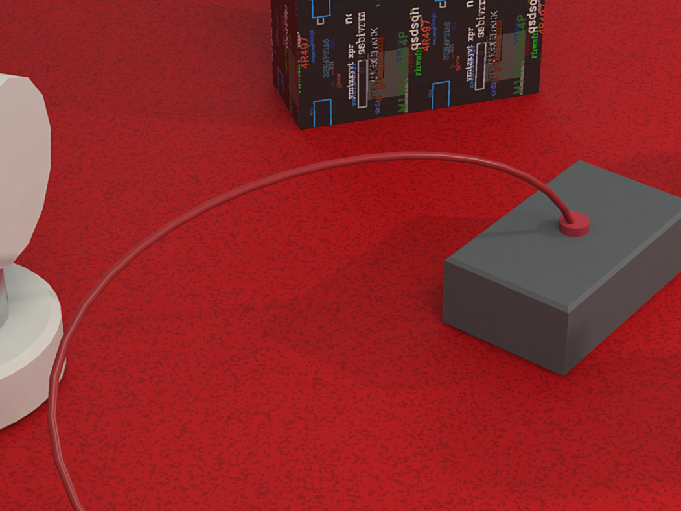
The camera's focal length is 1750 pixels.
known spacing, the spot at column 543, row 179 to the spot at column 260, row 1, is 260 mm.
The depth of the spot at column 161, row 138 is 931 mm.
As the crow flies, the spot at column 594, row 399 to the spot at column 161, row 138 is 302 mm.
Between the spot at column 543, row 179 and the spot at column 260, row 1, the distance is 260 mm.
